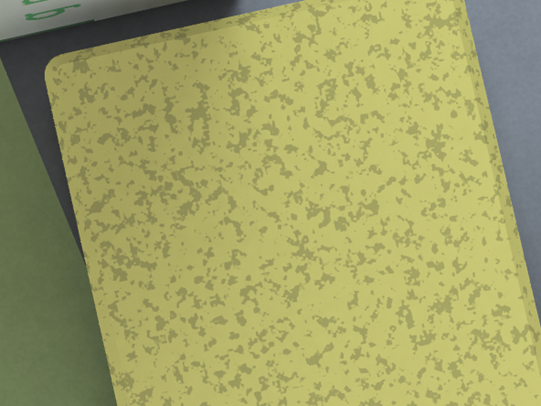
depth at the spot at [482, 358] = 941 mm
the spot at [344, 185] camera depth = 945 mm
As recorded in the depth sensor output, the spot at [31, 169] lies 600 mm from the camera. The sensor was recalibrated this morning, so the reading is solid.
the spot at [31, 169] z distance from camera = 600 mm
